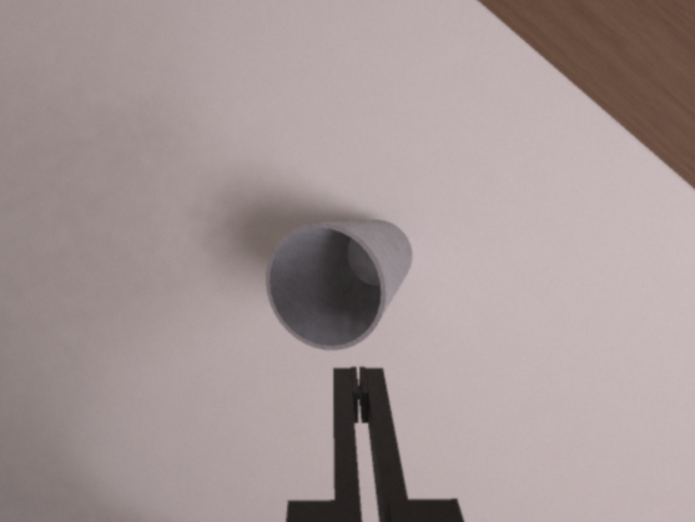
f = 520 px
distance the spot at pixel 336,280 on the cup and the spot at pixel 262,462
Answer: It's about 8.8 inches.
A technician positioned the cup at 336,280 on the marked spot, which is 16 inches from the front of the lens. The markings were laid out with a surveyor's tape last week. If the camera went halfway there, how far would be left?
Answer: It works out to 8 inches.
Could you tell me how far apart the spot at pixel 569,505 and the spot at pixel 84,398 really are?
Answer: It comes to 19.8 inches.
